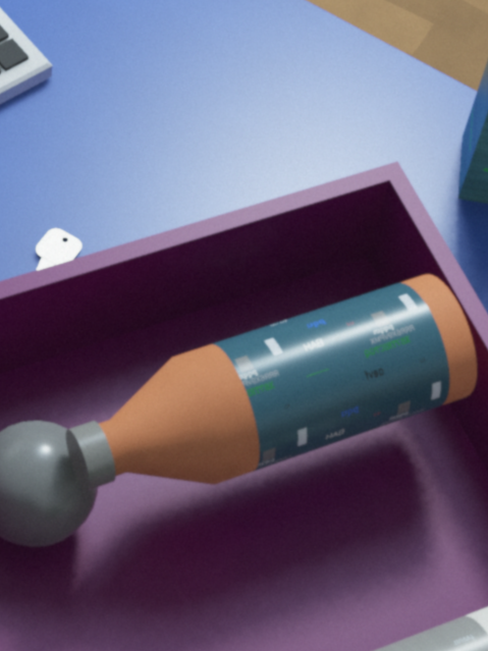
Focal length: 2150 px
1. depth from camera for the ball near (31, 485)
1.013 m.
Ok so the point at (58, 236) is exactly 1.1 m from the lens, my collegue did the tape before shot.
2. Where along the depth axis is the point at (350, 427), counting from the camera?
0.979 m.
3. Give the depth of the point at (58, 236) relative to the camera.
1.1 m.
